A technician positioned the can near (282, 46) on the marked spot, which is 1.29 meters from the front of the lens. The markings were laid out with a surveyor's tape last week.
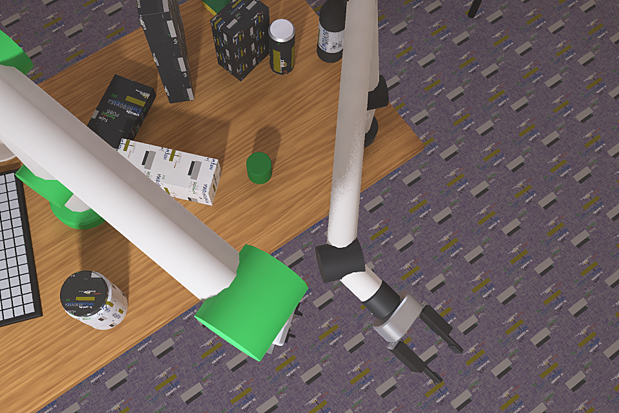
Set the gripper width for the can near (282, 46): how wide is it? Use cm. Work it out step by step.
Depth = 129.0 cm (given)
Opposite edges: (269, 46), (294, 46)
Apparent size = 294 − 269 = 25 px
Focal length ≈ 650 px
True size = depth × apparent size / focal length = 129.0 × 25 / 650 = 5.0 cm
